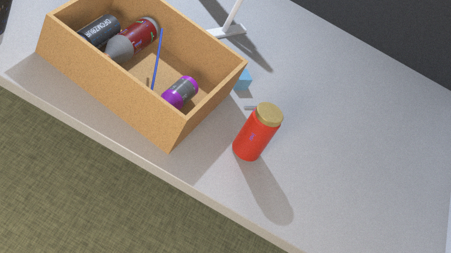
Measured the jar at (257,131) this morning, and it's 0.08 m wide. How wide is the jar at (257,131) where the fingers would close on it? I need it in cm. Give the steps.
Real span ≈ 8.0 cm (from the question)
There's nothing to calculate: the width is 8.0 cm.
